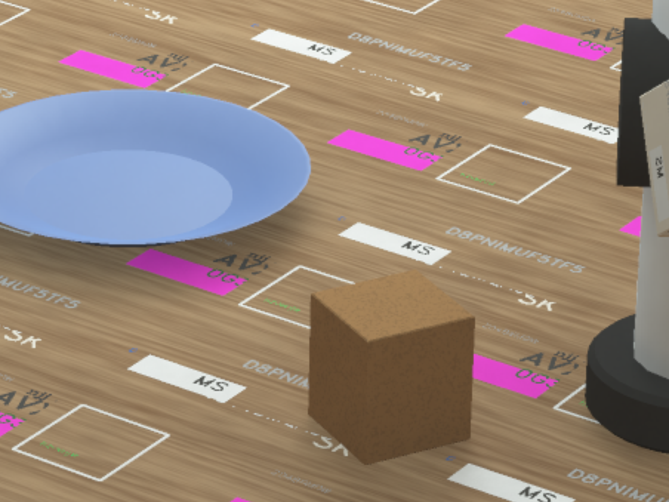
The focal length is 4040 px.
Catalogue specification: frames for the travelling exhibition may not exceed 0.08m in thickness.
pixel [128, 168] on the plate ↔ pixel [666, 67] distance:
0.5m
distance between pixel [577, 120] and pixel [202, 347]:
0.41m
